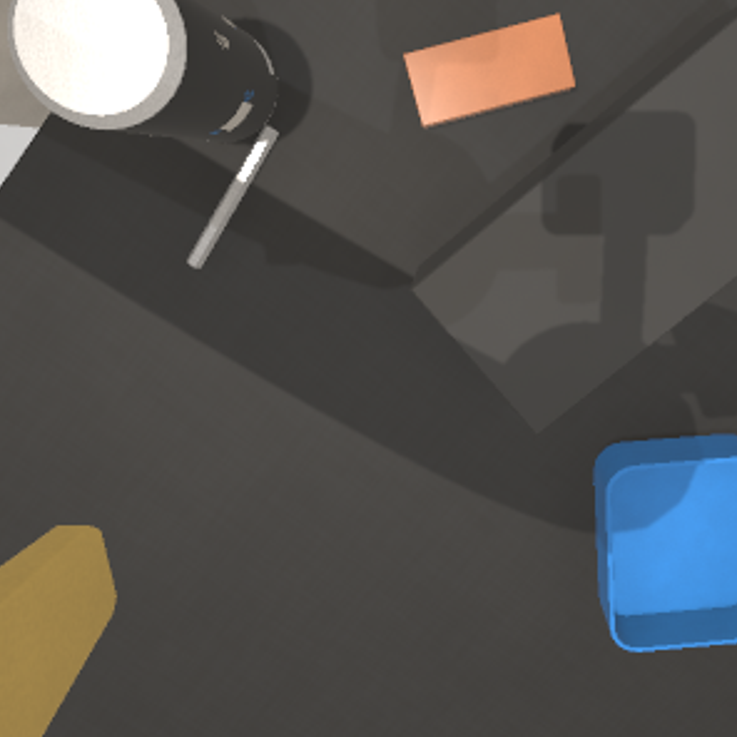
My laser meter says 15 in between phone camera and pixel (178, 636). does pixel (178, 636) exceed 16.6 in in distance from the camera No.
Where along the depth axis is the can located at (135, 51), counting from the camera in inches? 8 in.
